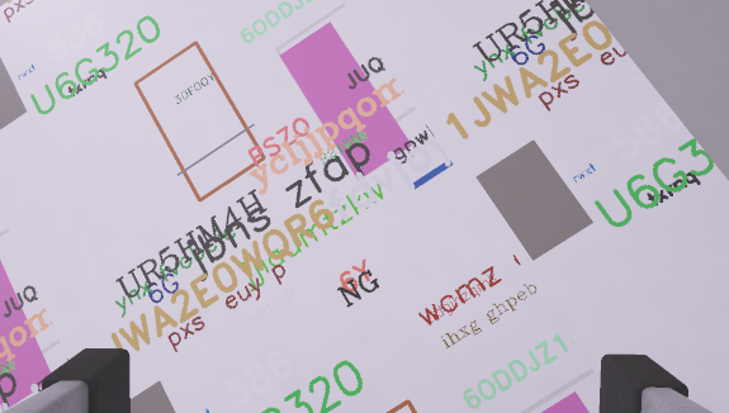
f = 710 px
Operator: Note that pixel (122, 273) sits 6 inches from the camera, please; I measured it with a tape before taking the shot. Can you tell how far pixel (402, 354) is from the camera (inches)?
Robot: 5.4 inches
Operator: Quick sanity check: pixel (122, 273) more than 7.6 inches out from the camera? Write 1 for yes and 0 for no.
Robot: 0
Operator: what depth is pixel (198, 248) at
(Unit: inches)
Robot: 5.9 inches
